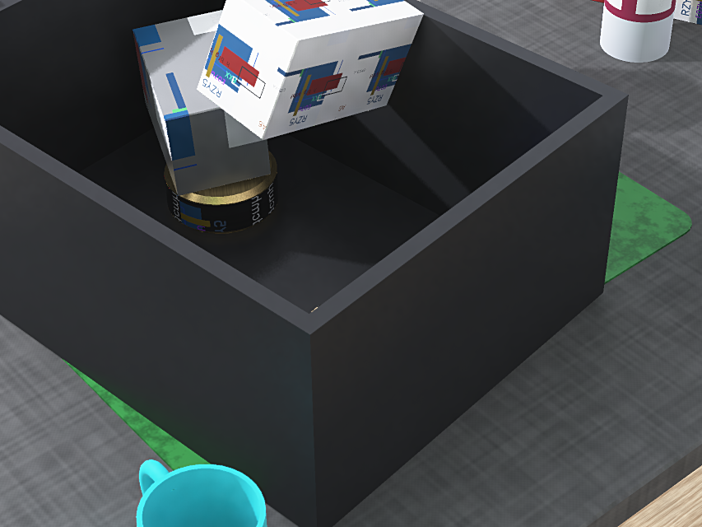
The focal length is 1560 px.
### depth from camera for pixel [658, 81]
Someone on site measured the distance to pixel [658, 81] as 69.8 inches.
Depth: 69.8 inches.

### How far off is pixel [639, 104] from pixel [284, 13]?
21.6 inches

